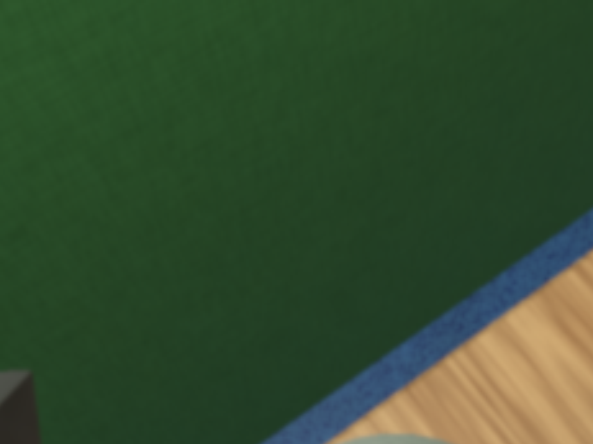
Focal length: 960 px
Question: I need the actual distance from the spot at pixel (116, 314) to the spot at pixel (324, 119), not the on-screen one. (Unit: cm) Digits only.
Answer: 17.7

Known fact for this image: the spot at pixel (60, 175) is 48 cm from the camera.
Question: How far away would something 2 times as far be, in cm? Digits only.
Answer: 96

